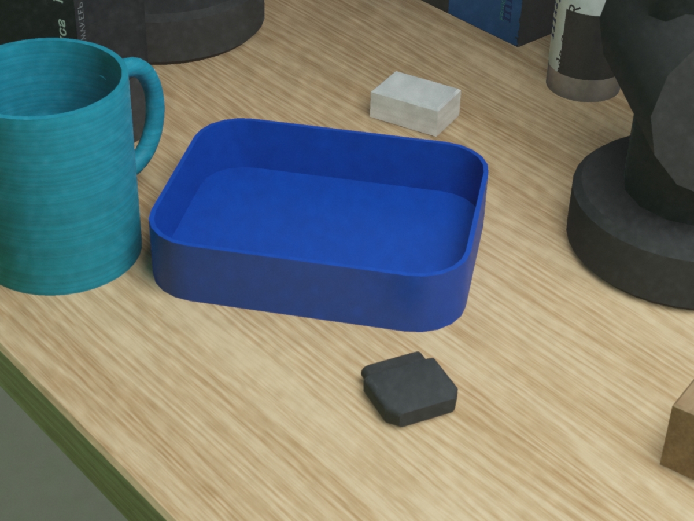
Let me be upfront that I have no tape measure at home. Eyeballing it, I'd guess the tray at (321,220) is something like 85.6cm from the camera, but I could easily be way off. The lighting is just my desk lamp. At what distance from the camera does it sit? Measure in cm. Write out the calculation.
Actual span ≈ 16.0 cm
Edge pixels: (157, 199), (479, 244)
Span in pixels = √((479 − 157)² + (244 − 199)²) = 325 px
Focal length ≈ 1350 px
Distance = focal length × actual span / span in pixels = 1350 × 16.0 / 325 = 66.5 cm
